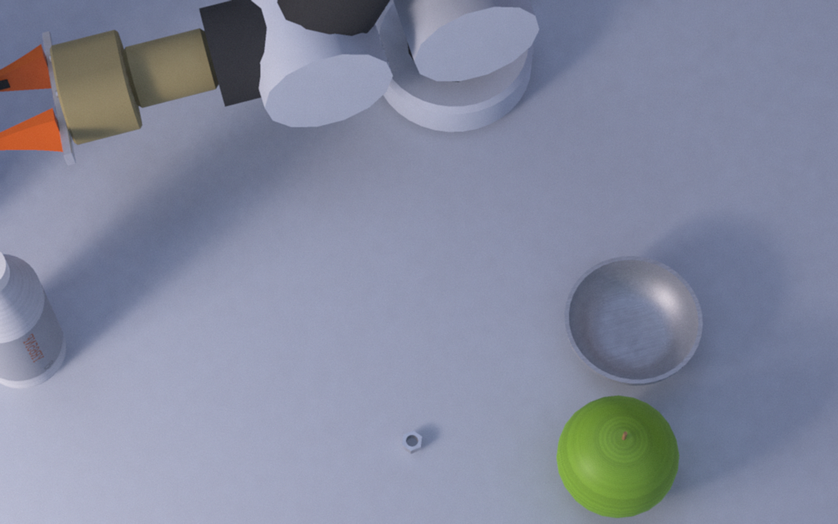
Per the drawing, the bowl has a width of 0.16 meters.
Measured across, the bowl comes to 0.16 meters.
